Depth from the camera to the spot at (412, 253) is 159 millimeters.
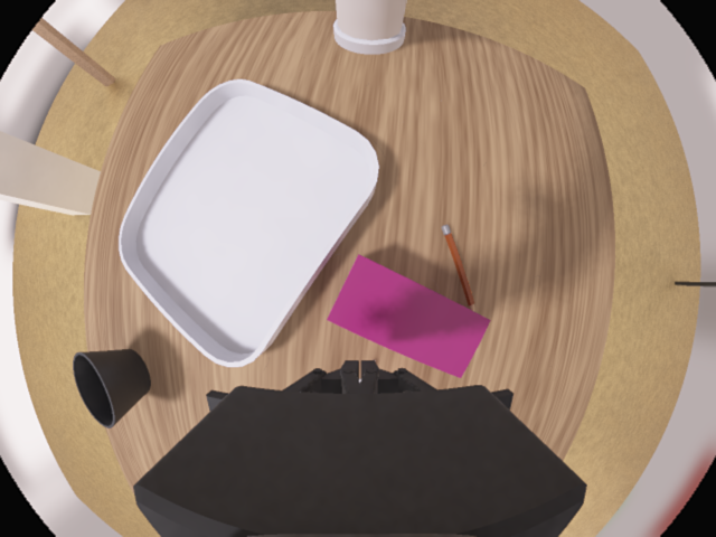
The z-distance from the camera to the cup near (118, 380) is 113 millimeters.
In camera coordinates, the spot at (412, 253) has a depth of 159 millimeters.
